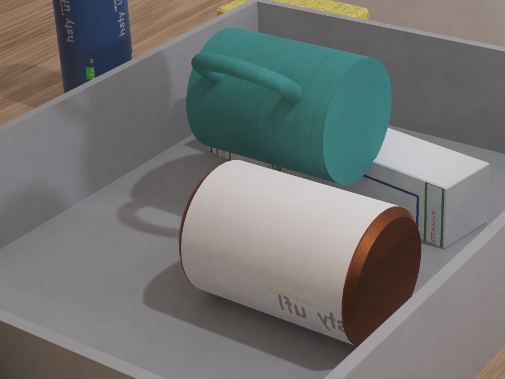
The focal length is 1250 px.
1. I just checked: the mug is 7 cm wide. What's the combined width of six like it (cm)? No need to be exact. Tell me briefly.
That comes to 42 cm.
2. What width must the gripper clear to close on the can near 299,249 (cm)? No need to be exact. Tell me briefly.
7 cm
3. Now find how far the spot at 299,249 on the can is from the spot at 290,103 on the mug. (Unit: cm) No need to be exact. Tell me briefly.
I get 11 cm.
